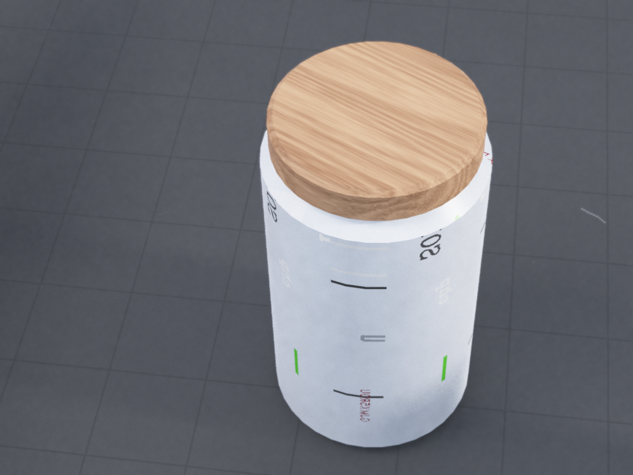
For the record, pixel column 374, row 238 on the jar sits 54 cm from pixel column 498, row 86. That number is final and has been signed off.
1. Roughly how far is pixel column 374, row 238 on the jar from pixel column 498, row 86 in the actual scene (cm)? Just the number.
54
